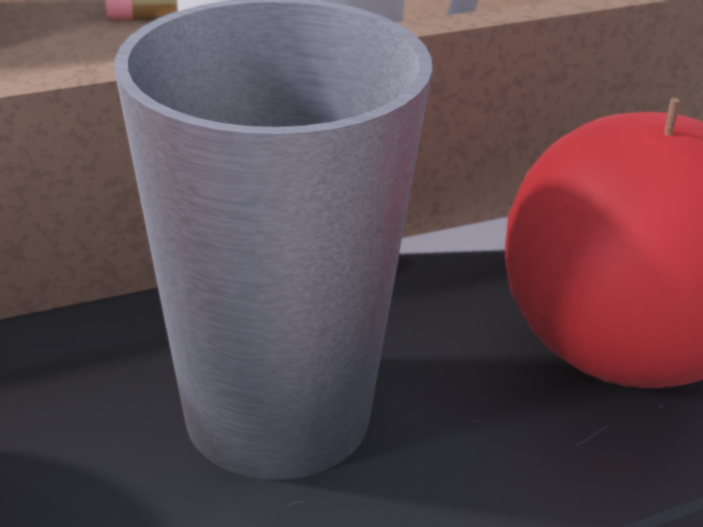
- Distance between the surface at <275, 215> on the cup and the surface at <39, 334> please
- 13.7cm
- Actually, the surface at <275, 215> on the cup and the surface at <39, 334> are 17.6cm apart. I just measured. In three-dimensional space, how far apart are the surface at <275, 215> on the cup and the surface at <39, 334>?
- 17.6cm
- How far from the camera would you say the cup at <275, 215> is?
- 35.7cm
